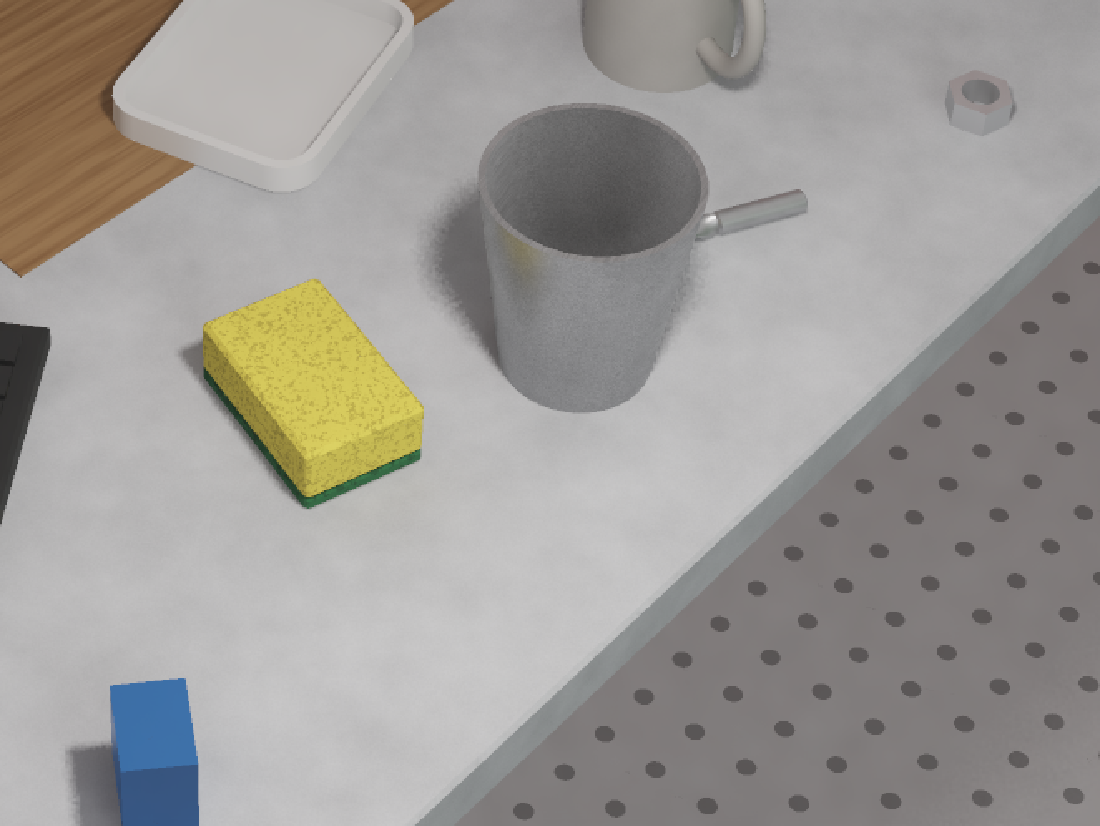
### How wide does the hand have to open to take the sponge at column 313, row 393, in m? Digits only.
0.06

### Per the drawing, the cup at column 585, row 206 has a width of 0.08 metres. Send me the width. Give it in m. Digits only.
0.08

